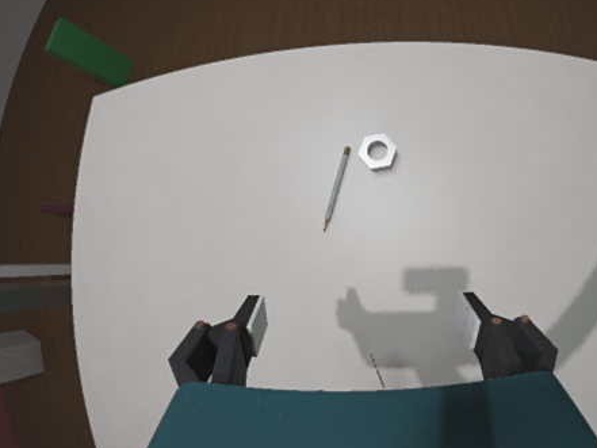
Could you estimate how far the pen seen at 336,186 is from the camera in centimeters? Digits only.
38.6

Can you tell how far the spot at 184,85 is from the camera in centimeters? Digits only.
48.9

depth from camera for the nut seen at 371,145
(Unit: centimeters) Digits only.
37.2

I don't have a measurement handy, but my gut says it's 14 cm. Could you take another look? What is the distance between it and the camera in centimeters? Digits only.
37.2

